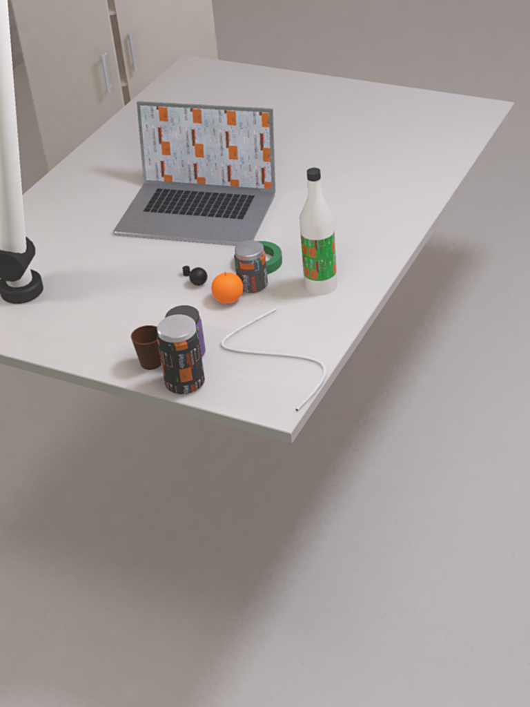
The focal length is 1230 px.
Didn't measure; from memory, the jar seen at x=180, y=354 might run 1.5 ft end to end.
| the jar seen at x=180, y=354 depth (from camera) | 8.2 ft |
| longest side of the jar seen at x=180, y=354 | 0.5 ft |
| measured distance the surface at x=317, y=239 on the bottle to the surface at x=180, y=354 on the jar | 1.4 ft |
